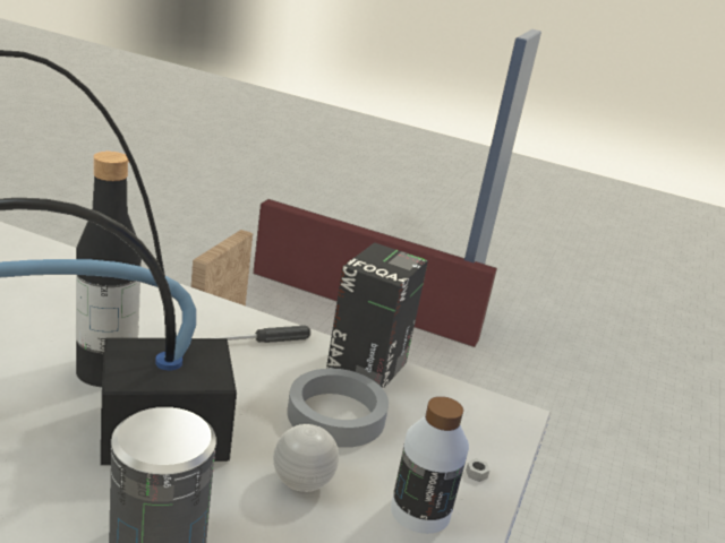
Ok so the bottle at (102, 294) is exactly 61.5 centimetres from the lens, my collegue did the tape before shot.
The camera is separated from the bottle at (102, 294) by 61.5 centimetres.
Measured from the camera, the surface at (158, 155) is 328.9 centimetres away.
